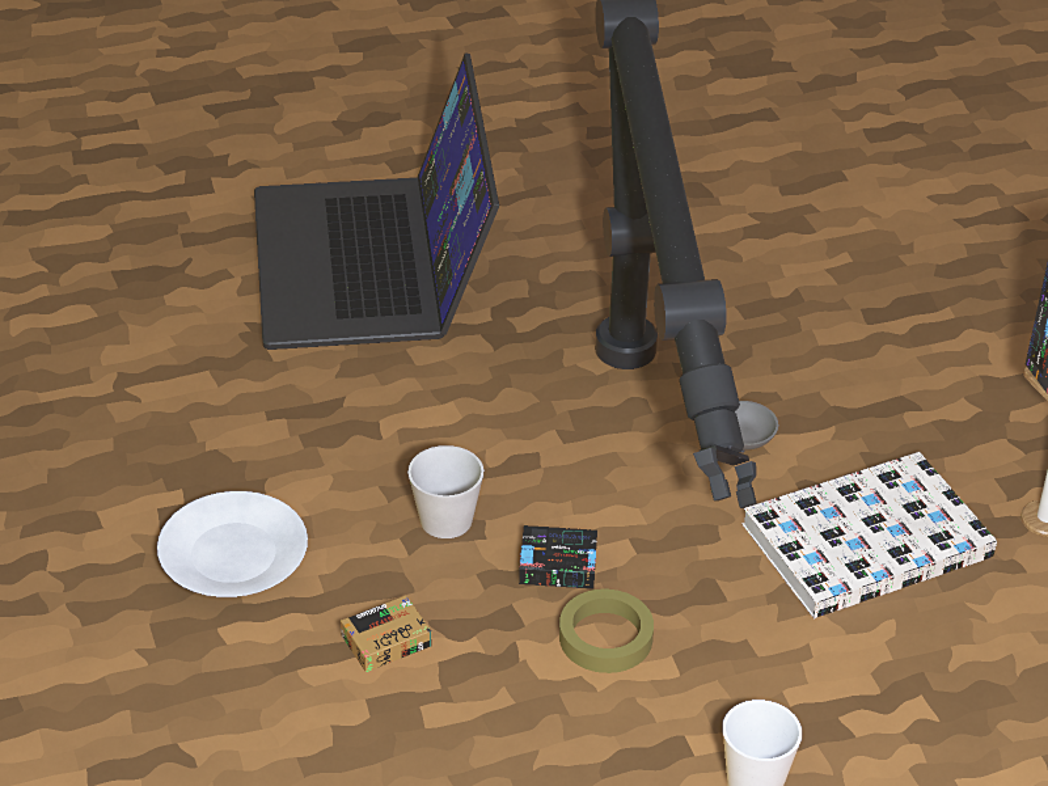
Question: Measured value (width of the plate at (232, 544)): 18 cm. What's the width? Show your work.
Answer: Physical size ≈ 18.0 cm (your figure)
So the width is 18.0 cm.
